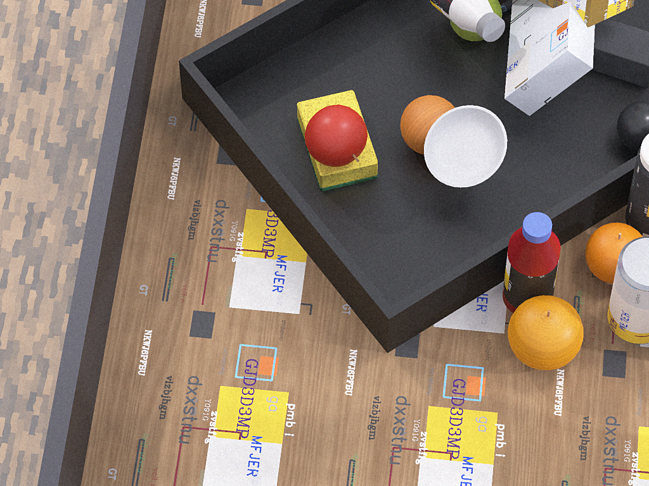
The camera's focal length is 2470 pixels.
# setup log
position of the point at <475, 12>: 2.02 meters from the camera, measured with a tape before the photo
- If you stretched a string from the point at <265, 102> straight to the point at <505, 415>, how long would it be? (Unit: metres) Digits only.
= 0.35
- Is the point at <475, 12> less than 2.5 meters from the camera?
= Yes
